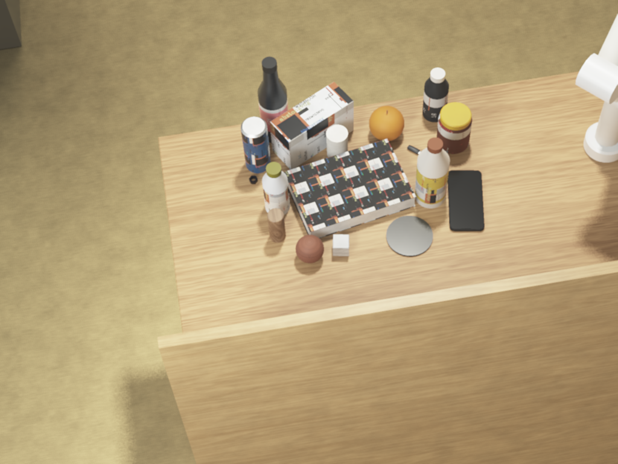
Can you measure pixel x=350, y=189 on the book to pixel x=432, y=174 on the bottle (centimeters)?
18 centimeters
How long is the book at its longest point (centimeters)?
23 centimeters
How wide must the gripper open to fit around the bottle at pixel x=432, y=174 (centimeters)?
6 centimeters
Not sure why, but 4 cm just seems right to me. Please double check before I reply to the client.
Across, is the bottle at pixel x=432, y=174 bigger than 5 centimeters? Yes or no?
Yes
